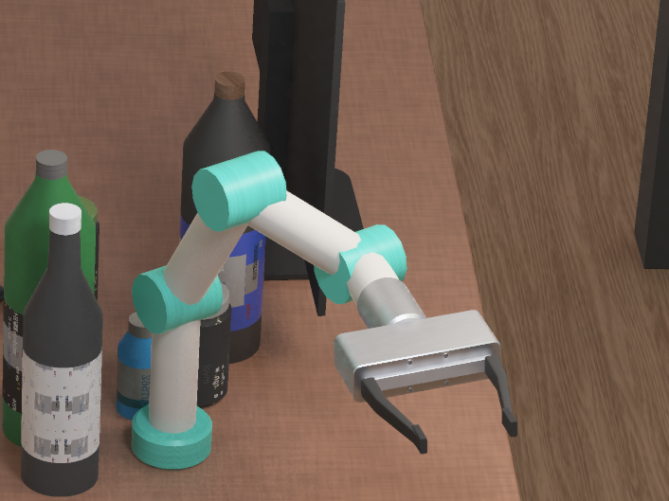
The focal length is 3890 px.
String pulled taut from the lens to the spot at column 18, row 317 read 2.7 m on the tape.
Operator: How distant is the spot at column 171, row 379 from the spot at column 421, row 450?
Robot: 0.3 m
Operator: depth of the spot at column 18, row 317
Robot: 2.7 m
